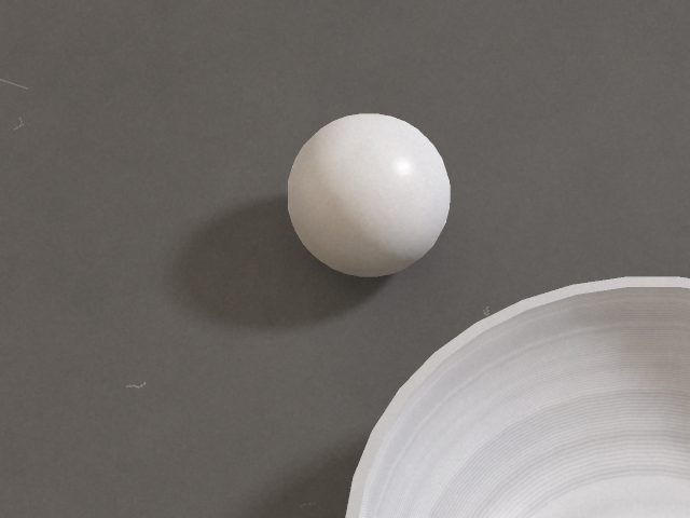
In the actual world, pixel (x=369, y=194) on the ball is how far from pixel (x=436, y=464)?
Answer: 7.2cm.
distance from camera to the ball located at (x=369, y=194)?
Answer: 60.8cm.
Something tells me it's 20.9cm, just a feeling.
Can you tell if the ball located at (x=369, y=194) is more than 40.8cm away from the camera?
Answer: Yep.
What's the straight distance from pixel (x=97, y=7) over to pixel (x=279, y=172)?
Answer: 7.9cm.
